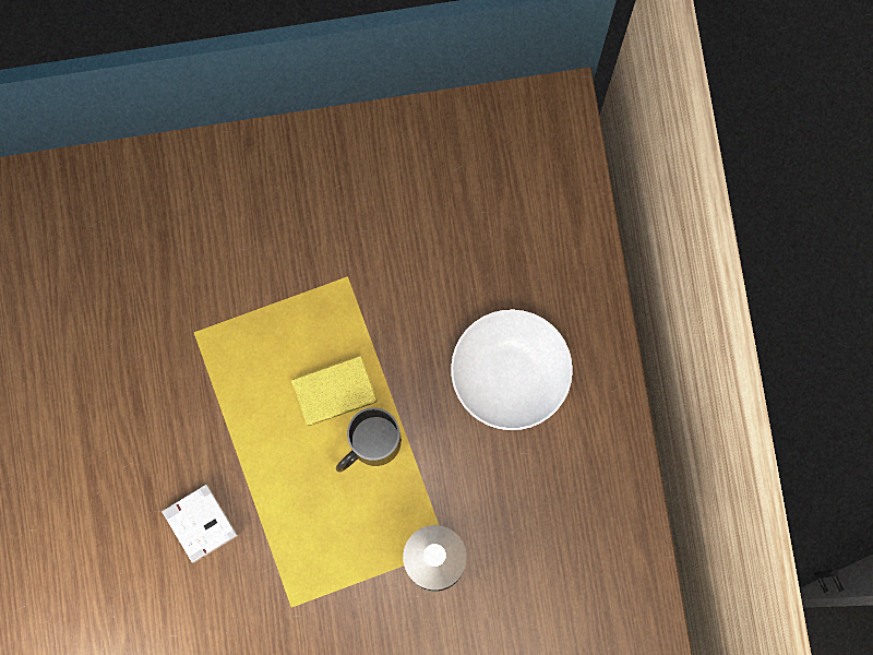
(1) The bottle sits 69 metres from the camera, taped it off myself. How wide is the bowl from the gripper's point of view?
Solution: Roughly 0.2 metres.
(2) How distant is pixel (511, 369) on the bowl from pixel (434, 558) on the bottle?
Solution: Roughly 0.4 metres.
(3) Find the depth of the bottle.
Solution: Roughly 2.7 metres. The 69 metres figure must have the wrong number or unit.
